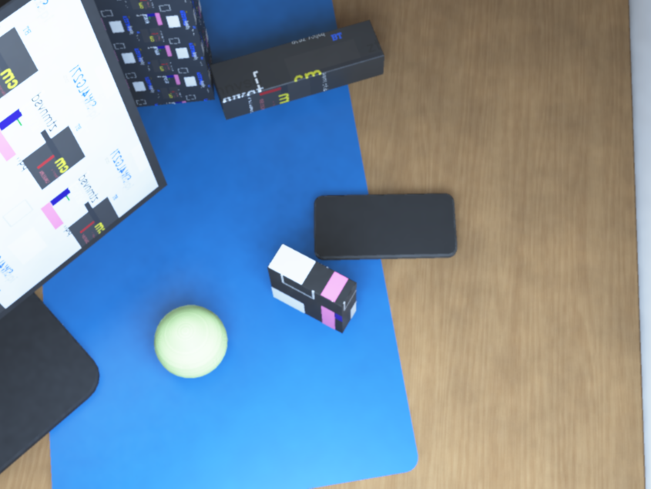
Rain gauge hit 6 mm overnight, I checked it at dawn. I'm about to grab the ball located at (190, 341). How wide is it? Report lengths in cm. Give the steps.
Distance from the camera ≈ 87.1 cm
Edges: (154, 341), (226, 341)
Size in the image = 226 - 154 = 72 px
Focal length ≈ 970 px
Actual size = distance from the camera × size in the image / focal length = 87.1 × 72 / 970 = 6.5 cm
